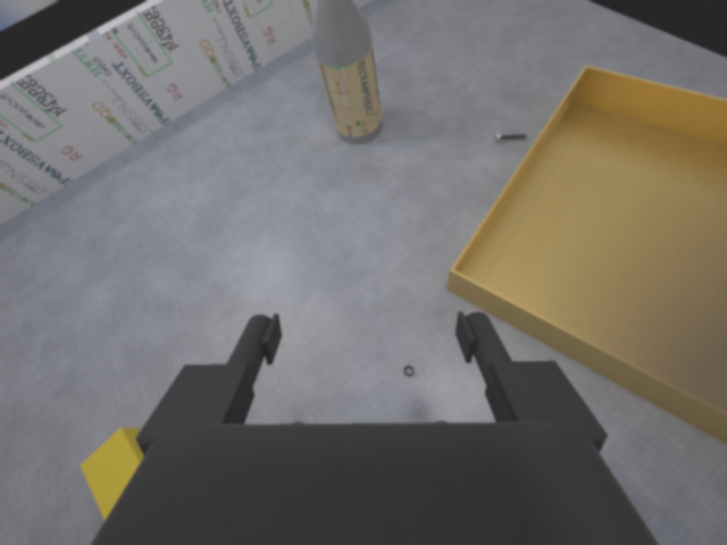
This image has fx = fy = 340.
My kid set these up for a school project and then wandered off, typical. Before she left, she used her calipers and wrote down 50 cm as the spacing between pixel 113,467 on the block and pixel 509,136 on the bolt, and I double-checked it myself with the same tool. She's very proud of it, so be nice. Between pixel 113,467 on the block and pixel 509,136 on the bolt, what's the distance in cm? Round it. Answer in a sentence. In the real scene, pixel 113,467 on the block and pixel 509,136 on the bolt are separated by 50 cm, point to point.
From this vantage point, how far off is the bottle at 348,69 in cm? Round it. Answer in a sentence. The bottle at 348,69 has a depth from the camera of 34 cm.
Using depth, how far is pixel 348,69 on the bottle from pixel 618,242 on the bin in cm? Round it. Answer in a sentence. Pixel 348,69 on the bottle and pixel 618,242 on the bin are 31 cm apart.
